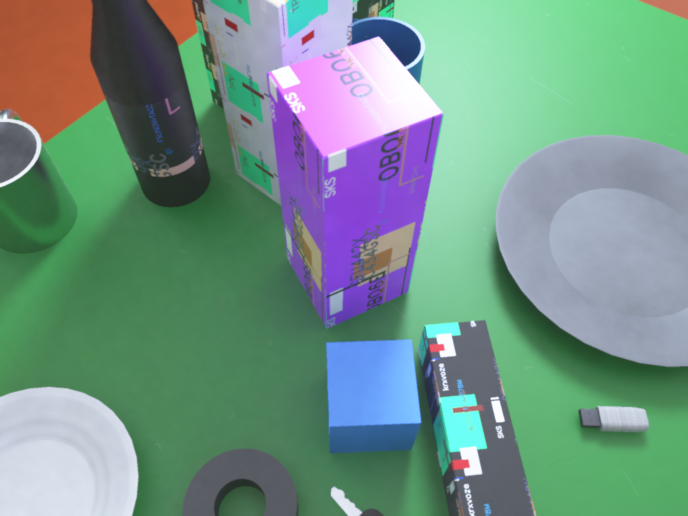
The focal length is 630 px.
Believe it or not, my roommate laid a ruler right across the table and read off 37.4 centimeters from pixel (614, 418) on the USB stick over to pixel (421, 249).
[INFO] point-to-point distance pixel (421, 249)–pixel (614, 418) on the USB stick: 37.4 centimeters
